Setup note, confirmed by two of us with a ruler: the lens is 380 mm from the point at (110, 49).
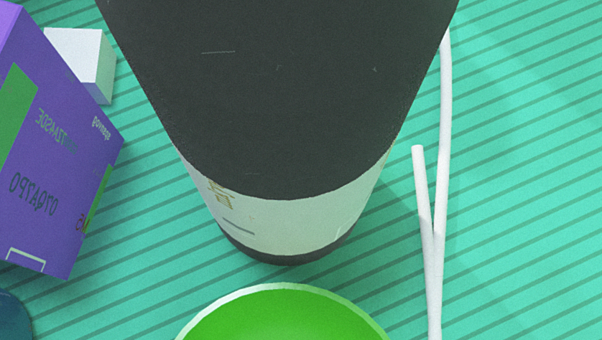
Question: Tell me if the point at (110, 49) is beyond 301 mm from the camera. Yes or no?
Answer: yes

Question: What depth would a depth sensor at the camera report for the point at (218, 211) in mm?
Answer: 270

